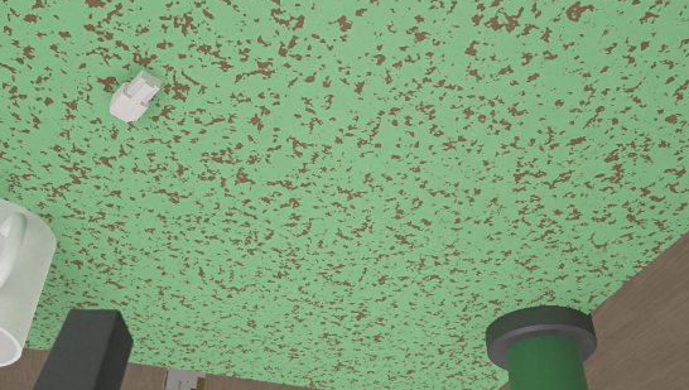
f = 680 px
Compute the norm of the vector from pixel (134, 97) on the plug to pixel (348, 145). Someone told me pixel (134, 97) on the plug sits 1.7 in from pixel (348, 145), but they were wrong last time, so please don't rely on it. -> about 4.9 in
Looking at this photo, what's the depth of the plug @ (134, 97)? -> about 14.4 in
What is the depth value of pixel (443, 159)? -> about 16.4 in
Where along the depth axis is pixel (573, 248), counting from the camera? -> about 19.2 in
